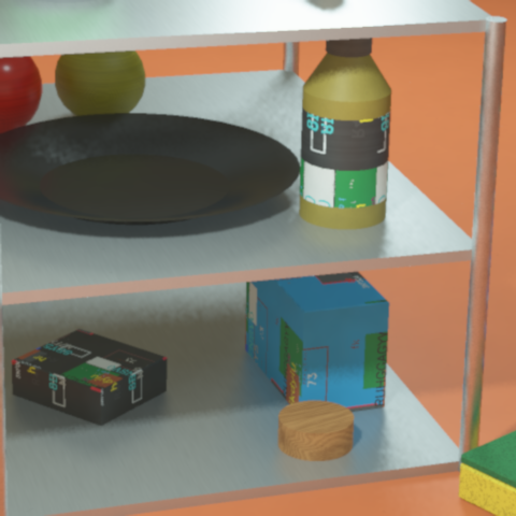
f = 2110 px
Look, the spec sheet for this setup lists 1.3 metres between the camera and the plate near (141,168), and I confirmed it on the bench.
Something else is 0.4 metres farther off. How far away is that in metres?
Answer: 1.7 metres.
